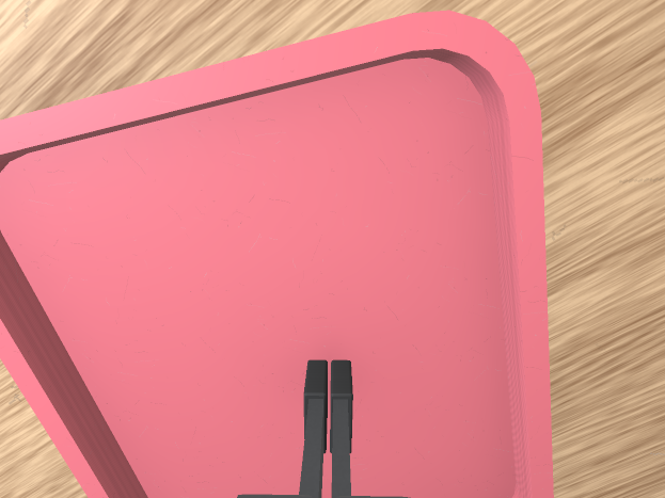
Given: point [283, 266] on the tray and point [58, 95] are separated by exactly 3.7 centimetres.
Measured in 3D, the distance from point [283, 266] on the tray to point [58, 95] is 3.7 centimetres.
